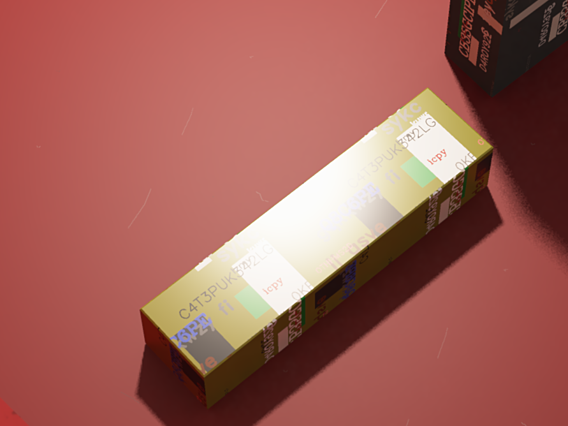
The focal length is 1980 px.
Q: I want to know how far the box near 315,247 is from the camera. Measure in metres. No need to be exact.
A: 0.96
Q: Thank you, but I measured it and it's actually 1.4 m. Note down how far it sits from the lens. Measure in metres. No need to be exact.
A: 1.4
